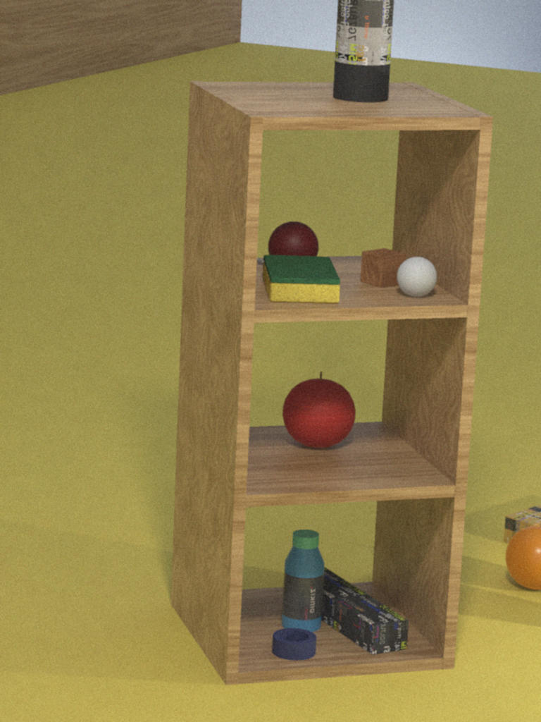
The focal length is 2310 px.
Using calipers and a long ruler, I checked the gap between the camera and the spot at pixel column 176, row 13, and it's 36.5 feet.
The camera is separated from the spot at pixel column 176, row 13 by 36.5 feet.
